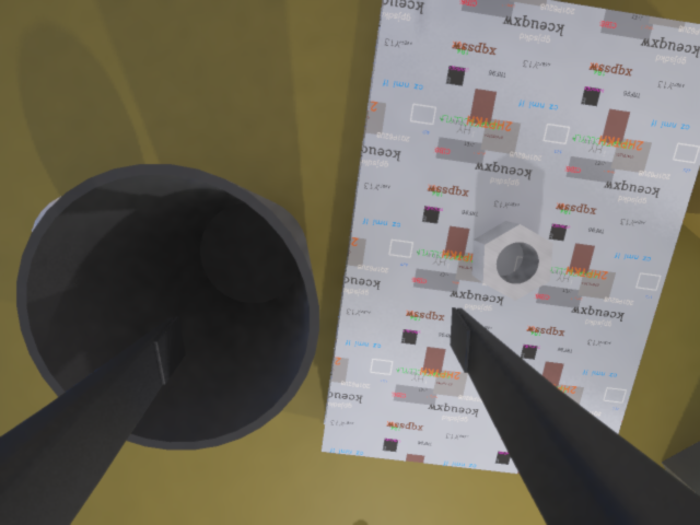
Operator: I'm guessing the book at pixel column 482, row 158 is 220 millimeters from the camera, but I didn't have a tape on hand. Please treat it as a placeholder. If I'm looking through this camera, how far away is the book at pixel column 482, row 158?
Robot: 195 millimeters
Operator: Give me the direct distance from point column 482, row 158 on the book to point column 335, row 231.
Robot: 87 millimeters
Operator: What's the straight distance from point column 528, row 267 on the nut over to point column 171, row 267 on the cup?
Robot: 177 millimeters
